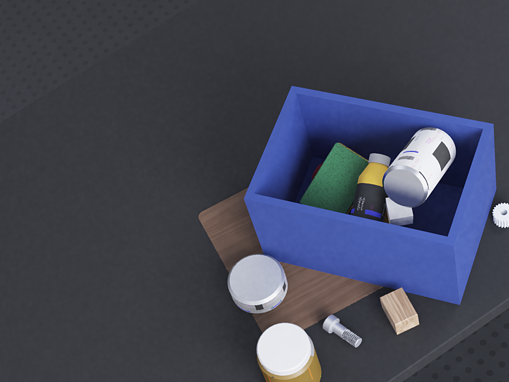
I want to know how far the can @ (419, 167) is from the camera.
Around 166 cm.
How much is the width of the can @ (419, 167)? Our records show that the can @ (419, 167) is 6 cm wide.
6 cm.
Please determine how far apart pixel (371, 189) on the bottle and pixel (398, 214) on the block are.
Around 5 cm.
